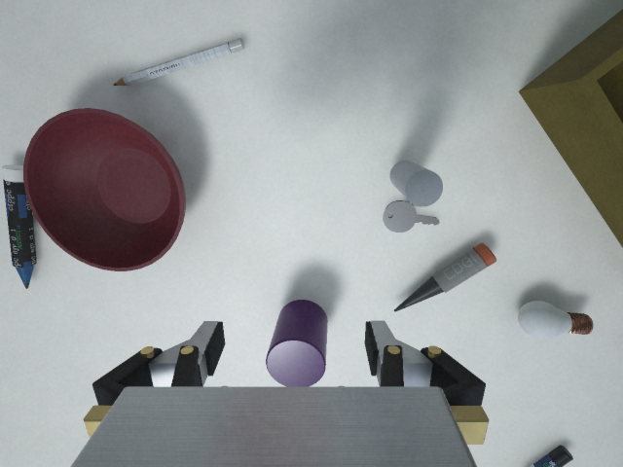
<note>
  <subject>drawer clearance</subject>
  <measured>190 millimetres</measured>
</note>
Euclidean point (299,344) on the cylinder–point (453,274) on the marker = 132 millimetres
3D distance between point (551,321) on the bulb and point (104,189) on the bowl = 374 millimetres
